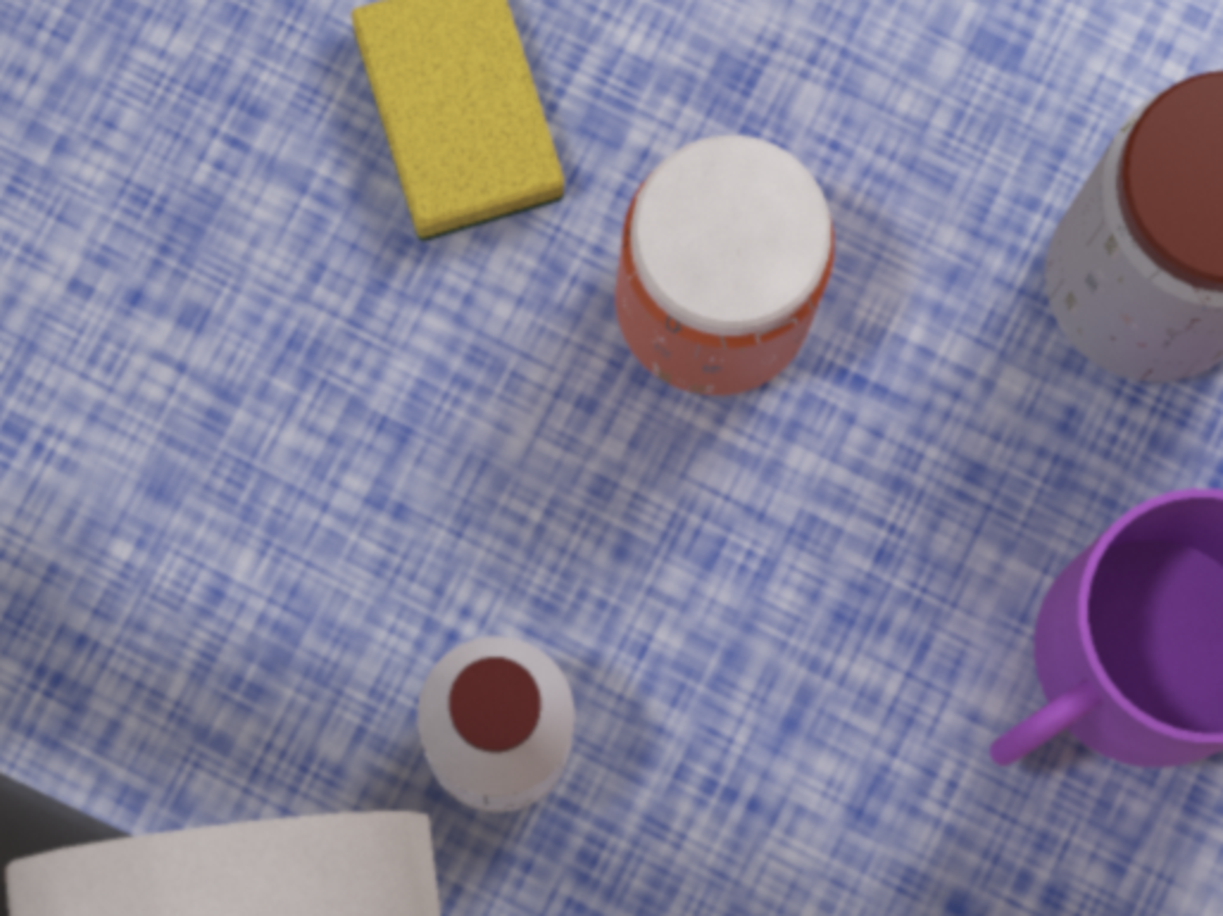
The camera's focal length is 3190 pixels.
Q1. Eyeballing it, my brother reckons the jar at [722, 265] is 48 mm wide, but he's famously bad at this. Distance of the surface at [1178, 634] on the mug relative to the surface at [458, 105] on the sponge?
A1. 324 mm

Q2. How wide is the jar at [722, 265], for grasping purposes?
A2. 70 mm

